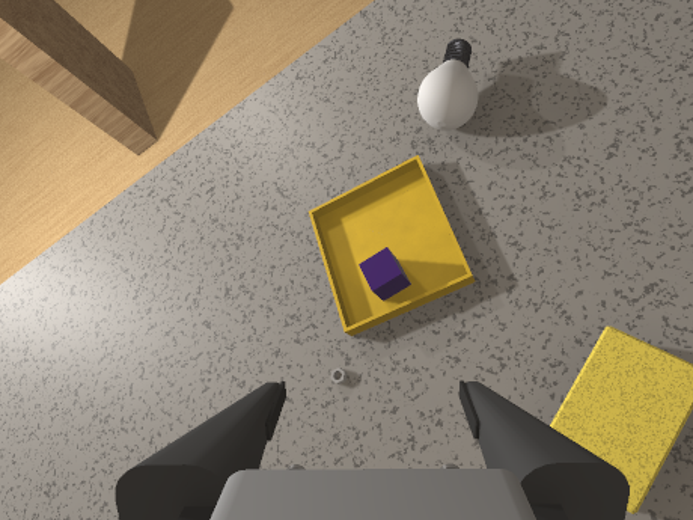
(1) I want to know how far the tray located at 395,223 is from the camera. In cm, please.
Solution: roughly 46 cm
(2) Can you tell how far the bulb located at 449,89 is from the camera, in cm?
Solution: roughly 43 cm
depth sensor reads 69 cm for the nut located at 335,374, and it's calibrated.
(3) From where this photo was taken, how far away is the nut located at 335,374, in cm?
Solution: 69 cm
